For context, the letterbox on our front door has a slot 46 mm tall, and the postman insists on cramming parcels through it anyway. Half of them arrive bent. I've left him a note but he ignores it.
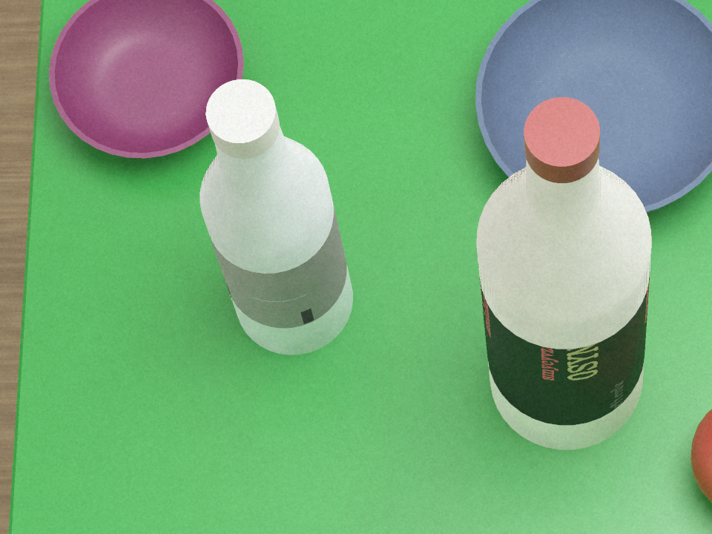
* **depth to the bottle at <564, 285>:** 1146 mm.
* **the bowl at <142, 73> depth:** 1422 mm.
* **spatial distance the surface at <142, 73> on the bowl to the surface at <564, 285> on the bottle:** 359 mm.
